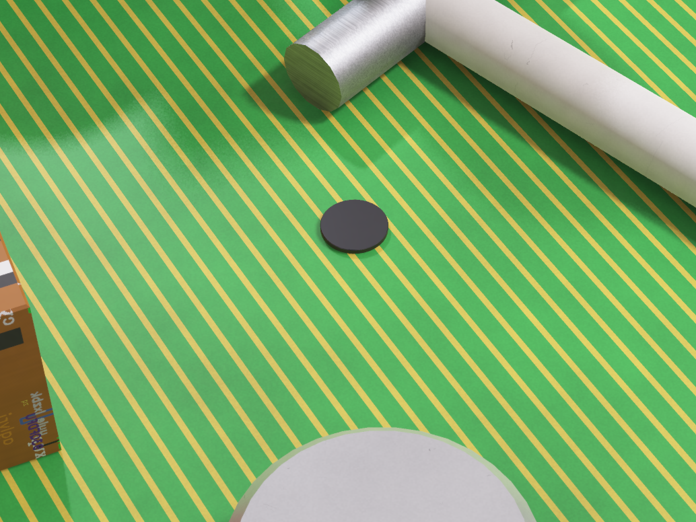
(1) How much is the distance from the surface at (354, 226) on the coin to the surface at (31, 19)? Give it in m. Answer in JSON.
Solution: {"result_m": 0.155}
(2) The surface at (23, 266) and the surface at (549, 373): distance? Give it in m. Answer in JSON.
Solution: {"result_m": 0.17}
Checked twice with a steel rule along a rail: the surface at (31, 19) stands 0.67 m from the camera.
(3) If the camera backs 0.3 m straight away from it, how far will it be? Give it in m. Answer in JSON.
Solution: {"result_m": 0.97}
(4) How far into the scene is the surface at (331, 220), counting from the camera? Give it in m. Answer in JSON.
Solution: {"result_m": 0.602}
